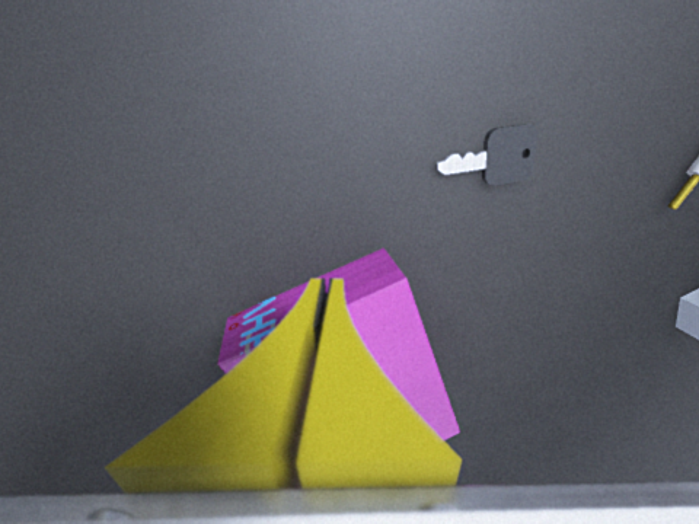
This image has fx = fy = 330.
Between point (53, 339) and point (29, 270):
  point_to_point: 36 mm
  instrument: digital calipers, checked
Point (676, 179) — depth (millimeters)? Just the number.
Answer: 194
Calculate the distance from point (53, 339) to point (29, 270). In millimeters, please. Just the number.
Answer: 36
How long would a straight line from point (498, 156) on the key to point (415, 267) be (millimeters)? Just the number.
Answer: 71
